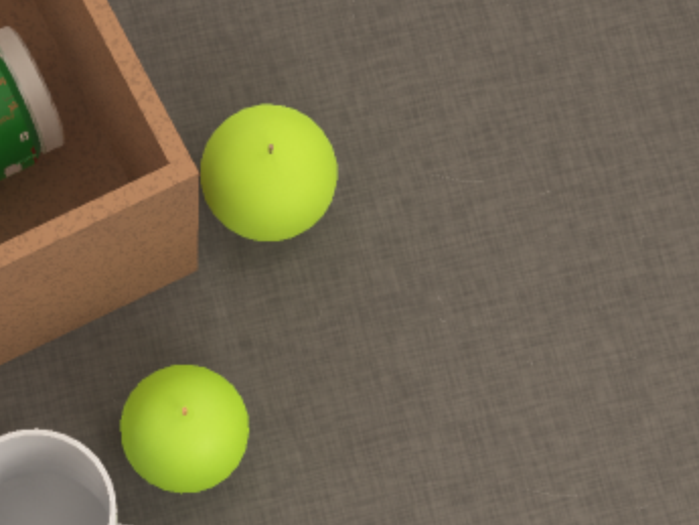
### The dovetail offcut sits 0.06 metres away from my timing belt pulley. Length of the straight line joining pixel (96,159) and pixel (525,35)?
roughly 0.27 metres

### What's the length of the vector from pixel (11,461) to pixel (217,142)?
They're about 0.21 metres apart.

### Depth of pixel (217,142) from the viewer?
That's 1.65 metres.

